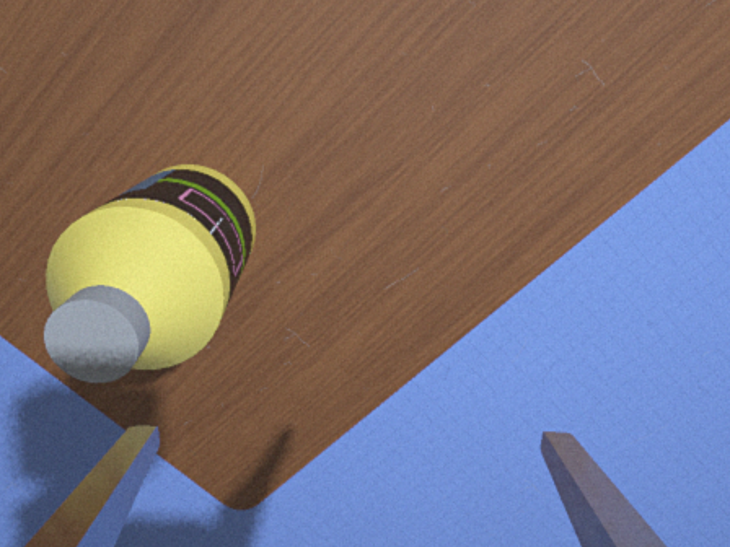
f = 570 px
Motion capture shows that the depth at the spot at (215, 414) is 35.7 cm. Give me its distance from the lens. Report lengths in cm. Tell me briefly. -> Along the camera's viewing axis, the spot at (215, 414) is 35.7 cm out.
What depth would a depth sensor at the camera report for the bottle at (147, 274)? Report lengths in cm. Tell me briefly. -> The bottle at (147, 274) sits 19.8 cm from the camera.
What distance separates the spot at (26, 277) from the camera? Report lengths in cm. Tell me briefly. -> The depth of the spot at (26, 277) is 32 cm.
